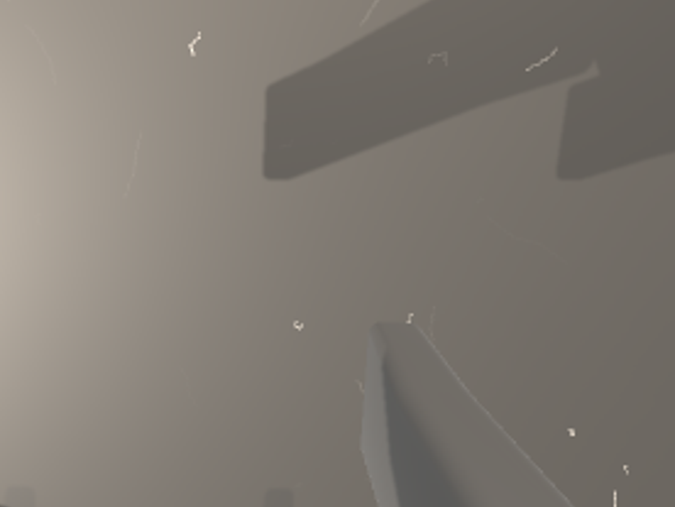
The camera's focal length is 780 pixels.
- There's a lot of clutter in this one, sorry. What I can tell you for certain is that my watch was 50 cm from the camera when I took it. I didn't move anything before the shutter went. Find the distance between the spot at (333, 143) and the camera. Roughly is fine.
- Close to 20 cm.
